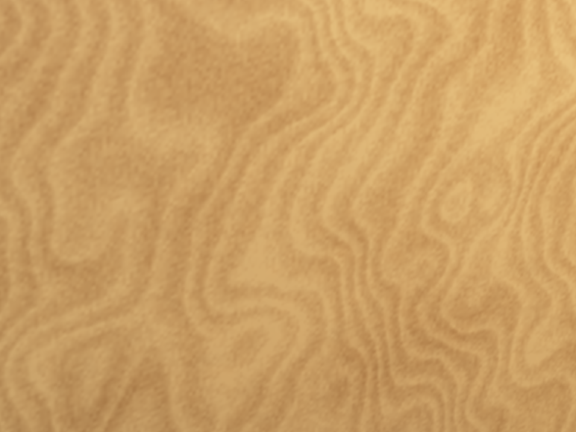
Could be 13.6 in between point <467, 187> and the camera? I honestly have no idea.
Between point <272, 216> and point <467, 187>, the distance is 1.9 in.
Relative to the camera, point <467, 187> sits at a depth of 16.2 in.
